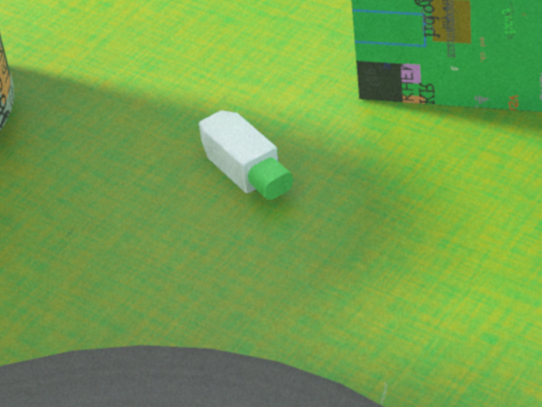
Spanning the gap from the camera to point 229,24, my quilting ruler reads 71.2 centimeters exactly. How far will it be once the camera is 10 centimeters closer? 61.2 centimeters
